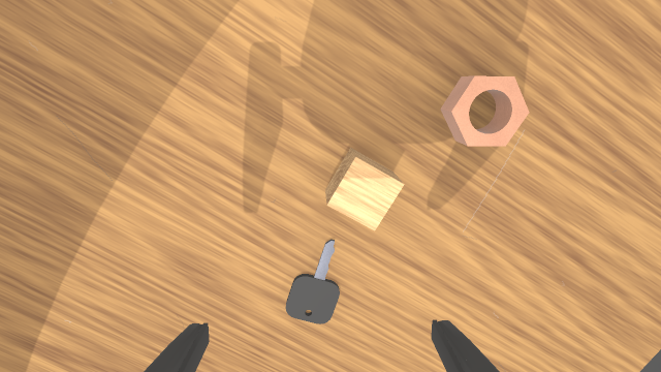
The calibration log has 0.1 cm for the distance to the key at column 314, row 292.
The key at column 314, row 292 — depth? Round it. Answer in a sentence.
I think there's been a mix-up: it looks like 22 cm, not 0.1 cm.

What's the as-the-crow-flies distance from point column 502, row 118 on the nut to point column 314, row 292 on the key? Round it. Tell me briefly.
Around 13 cm.

